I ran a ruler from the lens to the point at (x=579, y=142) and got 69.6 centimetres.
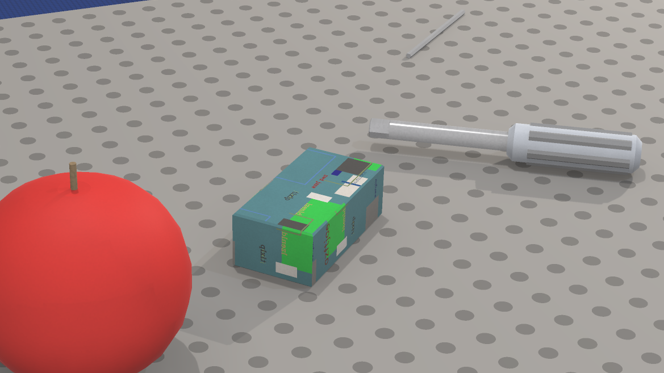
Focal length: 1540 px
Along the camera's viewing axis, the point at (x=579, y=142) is 69.6 centimetres out.
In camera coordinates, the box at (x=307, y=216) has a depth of 61.2 centimetres.
